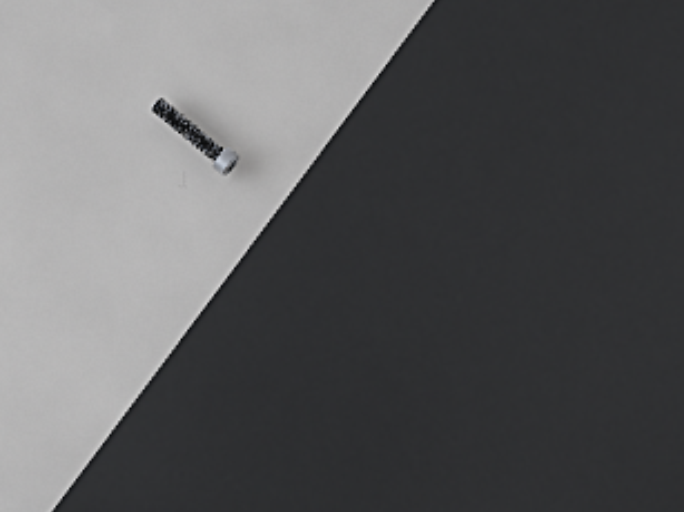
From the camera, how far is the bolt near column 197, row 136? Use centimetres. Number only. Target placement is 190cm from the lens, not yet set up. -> 28
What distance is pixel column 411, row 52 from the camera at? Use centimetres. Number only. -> 30
